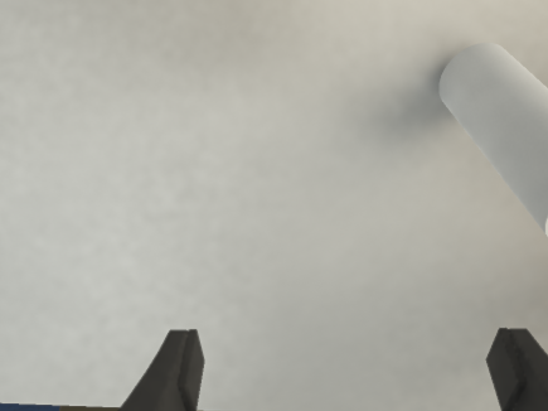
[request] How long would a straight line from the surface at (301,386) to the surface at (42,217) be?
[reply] 21.7 centimetres
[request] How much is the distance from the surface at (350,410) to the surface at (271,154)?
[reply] 26.5 centimetres
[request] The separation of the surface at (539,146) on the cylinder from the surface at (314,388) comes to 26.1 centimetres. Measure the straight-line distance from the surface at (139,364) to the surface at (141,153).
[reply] 15.2 centimetres
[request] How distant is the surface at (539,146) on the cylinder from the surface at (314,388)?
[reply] 26.1 centimetres
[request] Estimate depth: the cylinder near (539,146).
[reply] 14.6 centimetres
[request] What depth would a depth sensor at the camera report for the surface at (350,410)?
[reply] 39 centimetres
